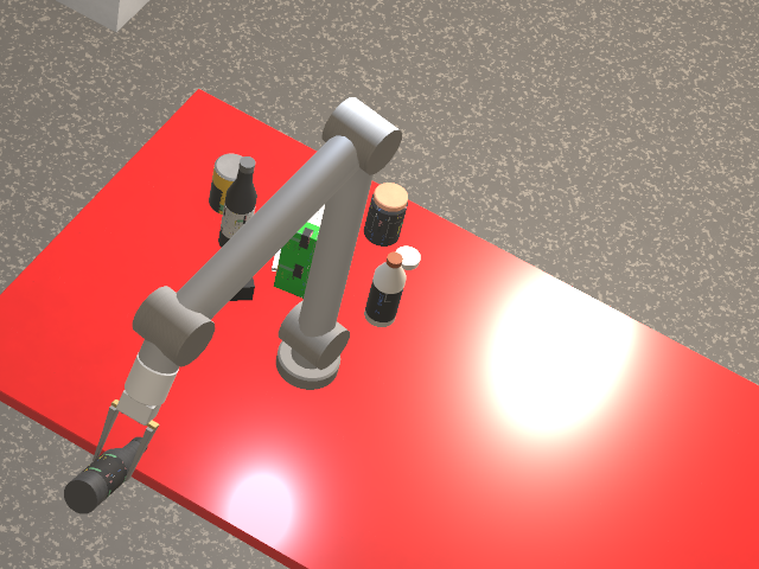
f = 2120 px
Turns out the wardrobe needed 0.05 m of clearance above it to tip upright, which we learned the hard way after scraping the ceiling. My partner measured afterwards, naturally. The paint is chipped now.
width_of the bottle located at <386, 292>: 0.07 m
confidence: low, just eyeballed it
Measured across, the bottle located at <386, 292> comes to 0.06 m.
